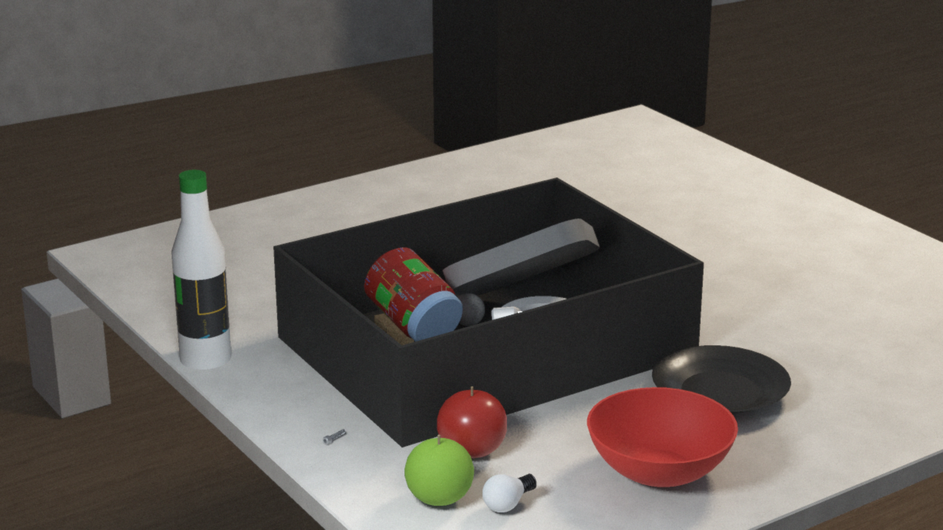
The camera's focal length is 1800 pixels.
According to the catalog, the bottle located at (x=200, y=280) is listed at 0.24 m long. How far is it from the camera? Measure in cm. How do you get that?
True size = 24.0 cm, as given
Opposite edges: (192, 170), (206, 369)
Apparent size = sqrt((206 - 192)^2 + (369 - 170)^2) = 199 px
Distance from the camera = focal length * true size / apparent size = 1800 * 24.0 / 199 = 217.1 cm
